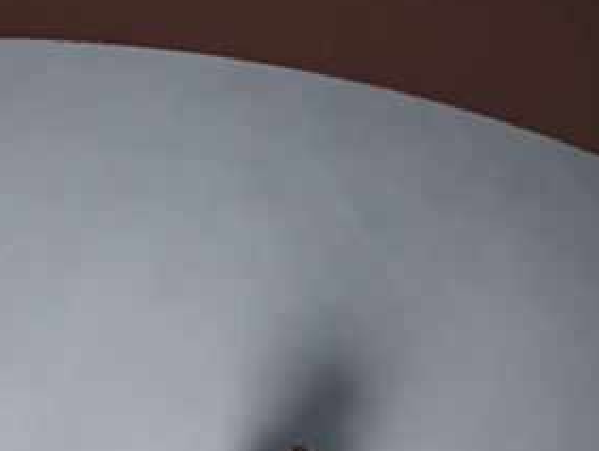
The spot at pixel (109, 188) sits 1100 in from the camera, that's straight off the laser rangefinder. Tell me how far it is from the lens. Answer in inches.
About 16.3 in, going by the photo. Is 1100 in a typo?
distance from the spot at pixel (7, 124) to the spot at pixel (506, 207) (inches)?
About 19.1 in.
